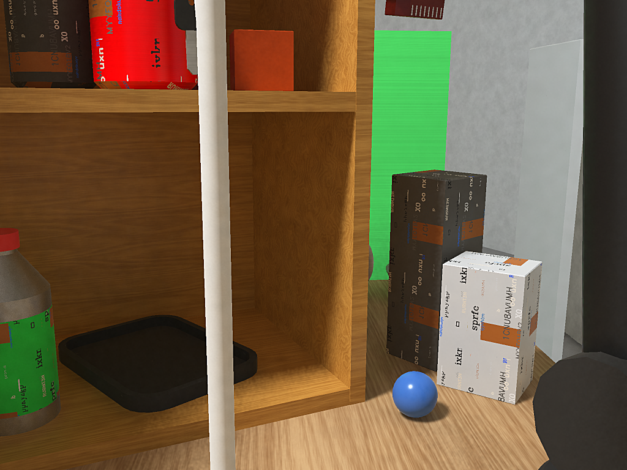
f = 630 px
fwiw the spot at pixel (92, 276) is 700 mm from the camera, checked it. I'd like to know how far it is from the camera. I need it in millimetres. 700 mm
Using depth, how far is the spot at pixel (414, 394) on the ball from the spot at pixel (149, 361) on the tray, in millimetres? roughly 264 mm
